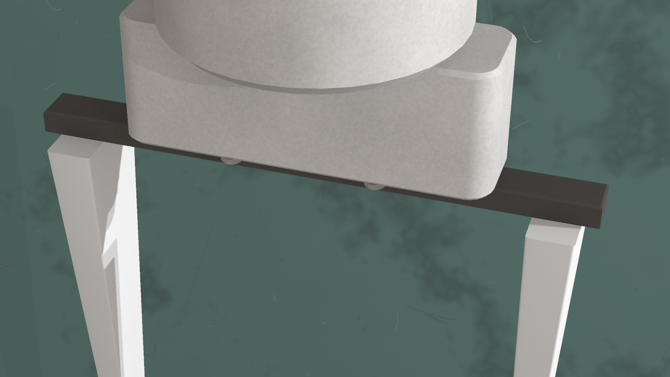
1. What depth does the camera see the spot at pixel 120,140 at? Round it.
~0.34 metres
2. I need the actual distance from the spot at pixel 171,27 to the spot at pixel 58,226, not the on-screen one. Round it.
~0.58 metres
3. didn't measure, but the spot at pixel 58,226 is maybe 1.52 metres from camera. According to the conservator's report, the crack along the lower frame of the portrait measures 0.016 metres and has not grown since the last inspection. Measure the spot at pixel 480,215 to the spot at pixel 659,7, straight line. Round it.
~0.14 metres
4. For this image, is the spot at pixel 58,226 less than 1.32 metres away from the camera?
Yes
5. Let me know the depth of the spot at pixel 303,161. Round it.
~0.32 metres
